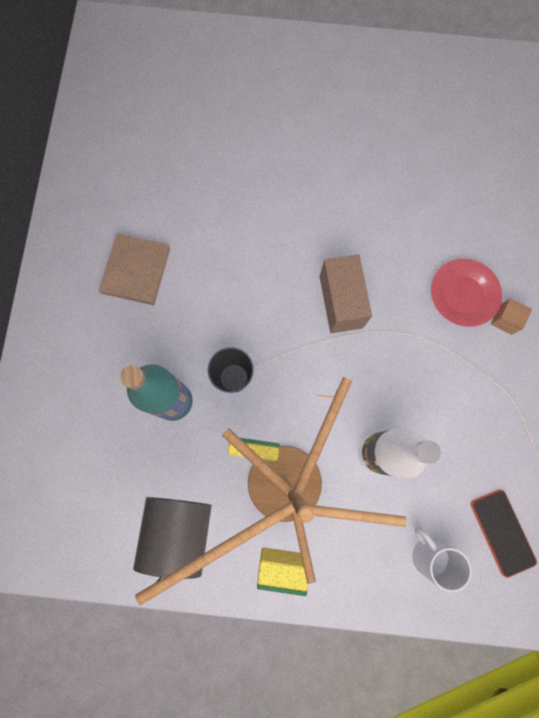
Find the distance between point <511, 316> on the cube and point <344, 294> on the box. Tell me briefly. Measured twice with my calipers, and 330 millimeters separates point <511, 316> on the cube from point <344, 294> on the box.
330 millimeters, going by the figure you gave.
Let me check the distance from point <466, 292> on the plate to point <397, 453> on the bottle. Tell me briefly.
It comes to 443 millimeters.
